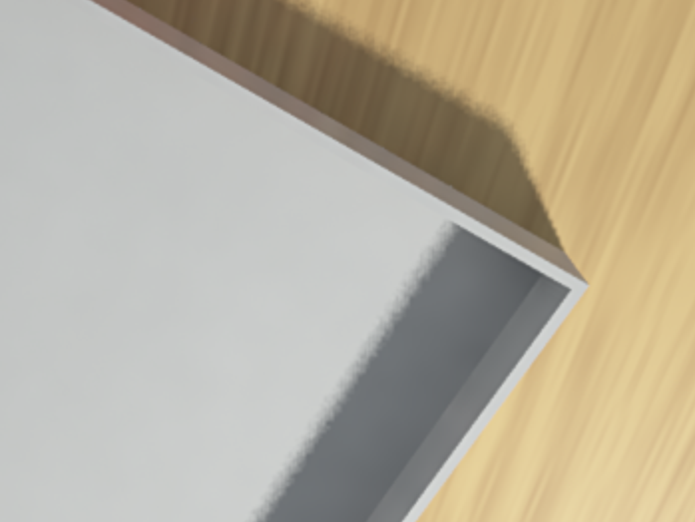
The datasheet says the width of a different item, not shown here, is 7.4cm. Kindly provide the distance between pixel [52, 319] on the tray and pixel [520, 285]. Roughly 12.3cm.
